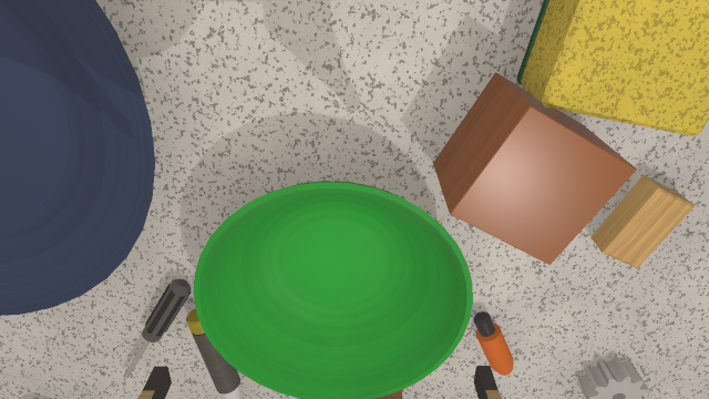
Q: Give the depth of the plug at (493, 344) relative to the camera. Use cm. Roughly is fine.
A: 30 centimetres.
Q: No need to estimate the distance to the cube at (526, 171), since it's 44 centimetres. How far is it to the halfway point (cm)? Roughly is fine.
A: 22 centimetres.
